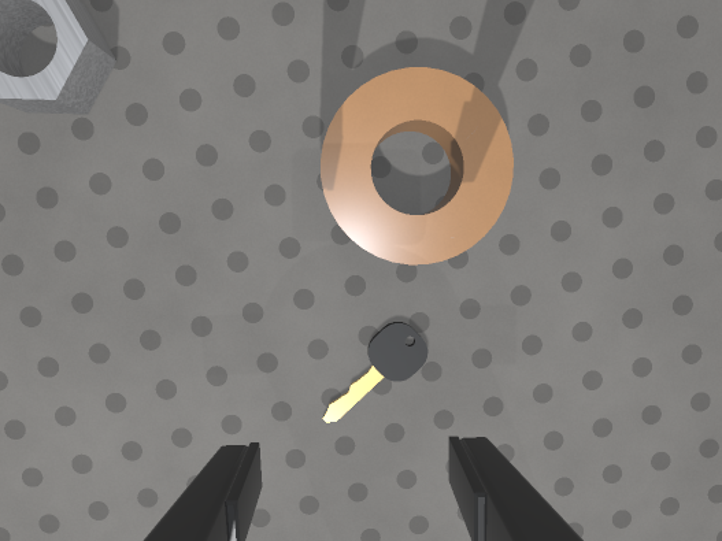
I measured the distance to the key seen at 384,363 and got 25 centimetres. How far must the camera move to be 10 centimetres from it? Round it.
15 centimetres
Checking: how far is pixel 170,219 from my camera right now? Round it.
Approximately 24 centimetres
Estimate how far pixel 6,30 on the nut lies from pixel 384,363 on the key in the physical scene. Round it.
Approximately 24 centimetres
